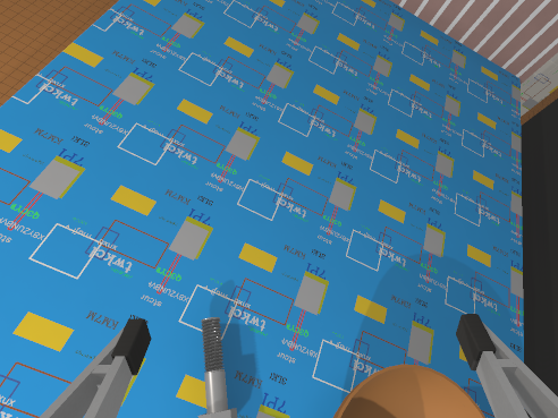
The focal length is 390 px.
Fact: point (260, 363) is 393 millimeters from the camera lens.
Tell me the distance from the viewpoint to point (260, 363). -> 393 millimeters
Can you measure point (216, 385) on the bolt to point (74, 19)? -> 1522 millimeters
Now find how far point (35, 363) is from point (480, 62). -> 890 millimeters
